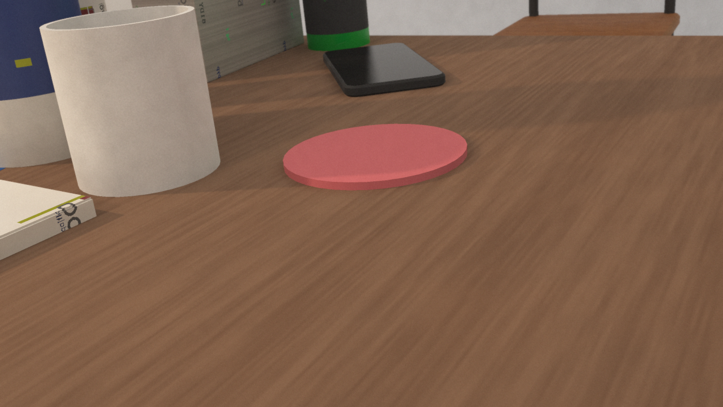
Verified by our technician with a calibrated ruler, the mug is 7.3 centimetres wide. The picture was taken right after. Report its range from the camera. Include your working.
Real size ~ 7.3 cm (from the question)
Endpoints: (60, 113), (208, 88)
Apparent size = sqrt((208 - 60)**2 + (113 - 88)**2) = 150 px
Focal length ~ 750 px
Depth = focal length * real size / apparent size = 750 * 7.3 / 150 = 36.5 cm
